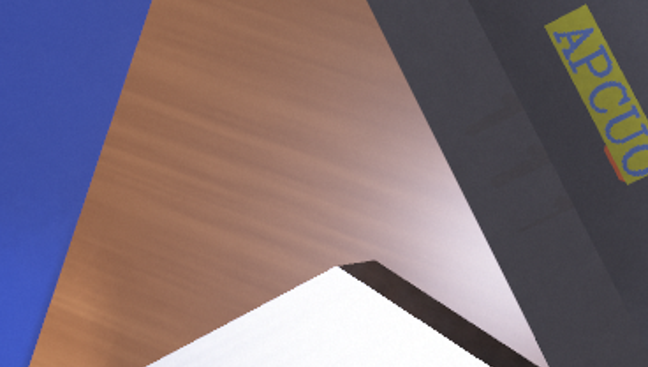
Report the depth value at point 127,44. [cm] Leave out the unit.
11.5
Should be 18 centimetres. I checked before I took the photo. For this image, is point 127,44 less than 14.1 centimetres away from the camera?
No
